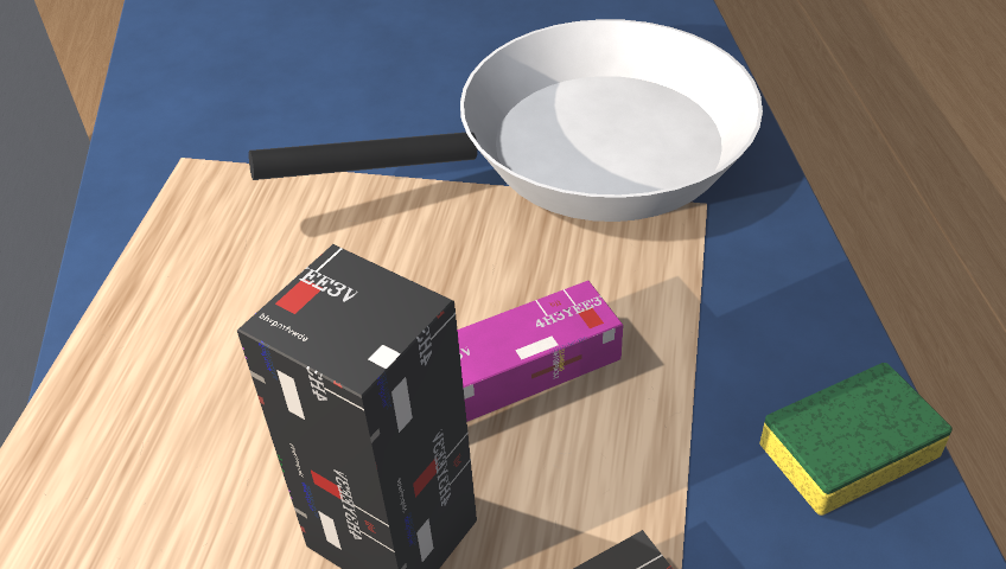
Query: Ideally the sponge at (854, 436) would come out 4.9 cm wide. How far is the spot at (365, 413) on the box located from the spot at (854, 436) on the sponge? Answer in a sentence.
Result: I'd say 31.7 cm.
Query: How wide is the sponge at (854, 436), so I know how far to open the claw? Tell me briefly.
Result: 6.5 cm
